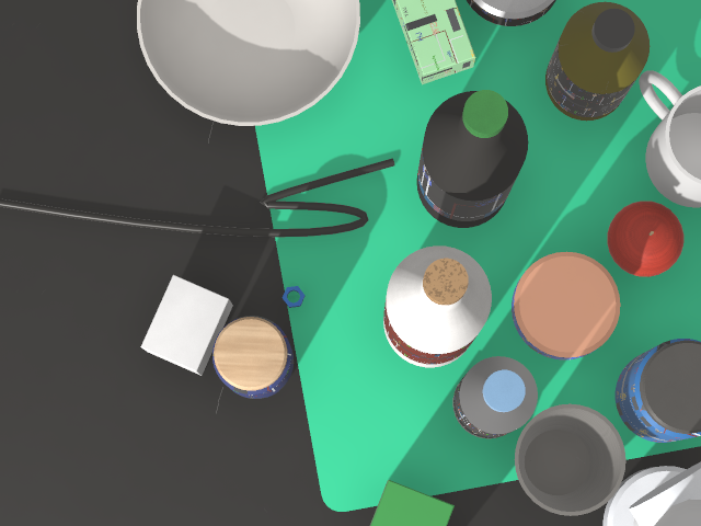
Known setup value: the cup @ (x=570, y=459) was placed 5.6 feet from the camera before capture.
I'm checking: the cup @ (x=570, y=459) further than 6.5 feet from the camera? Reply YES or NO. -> NO
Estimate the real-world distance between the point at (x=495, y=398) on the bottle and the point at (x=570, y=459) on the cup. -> 0.7 feet
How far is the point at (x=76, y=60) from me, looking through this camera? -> 5.8 feet
